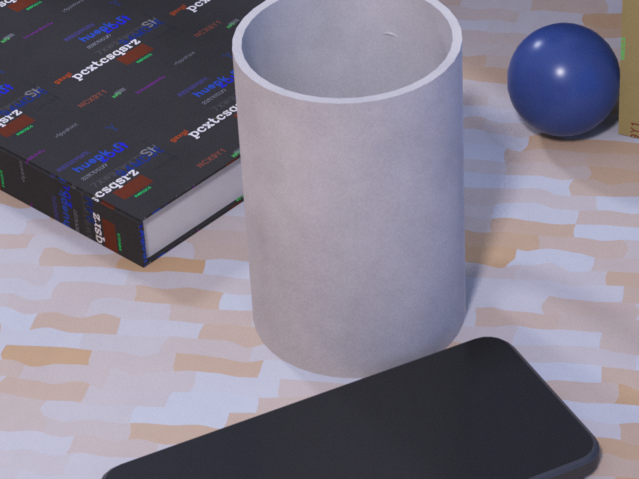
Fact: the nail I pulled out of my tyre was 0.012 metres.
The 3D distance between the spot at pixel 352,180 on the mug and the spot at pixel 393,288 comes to 0.048 metres.
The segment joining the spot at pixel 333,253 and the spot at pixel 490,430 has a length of 0.077 metres.
